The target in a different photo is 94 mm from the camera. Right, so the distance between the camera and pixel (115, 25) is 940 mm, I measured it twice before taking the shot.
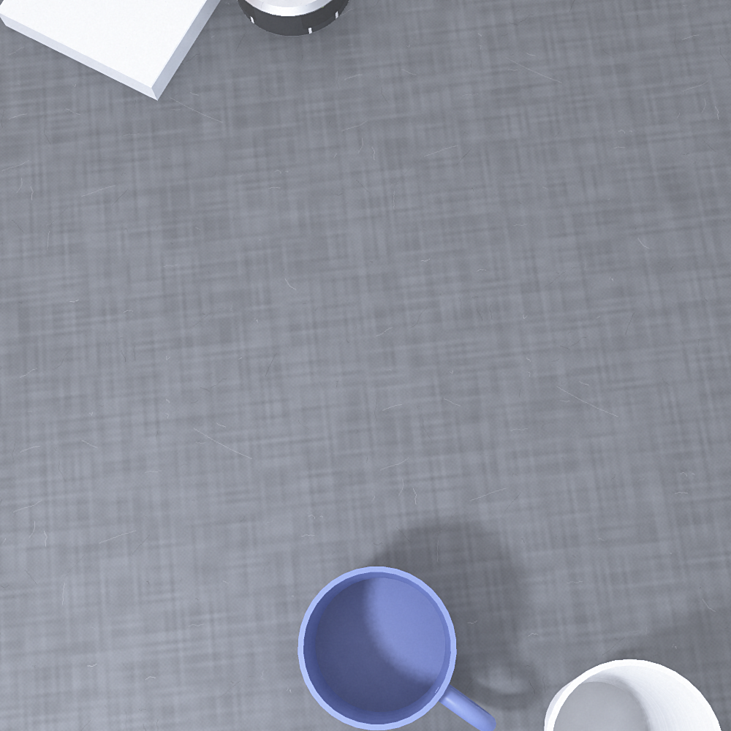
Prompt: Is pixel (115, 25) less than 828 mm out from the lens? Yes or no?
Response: no

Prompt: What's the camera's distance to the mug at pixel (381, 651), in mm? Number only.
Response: 830

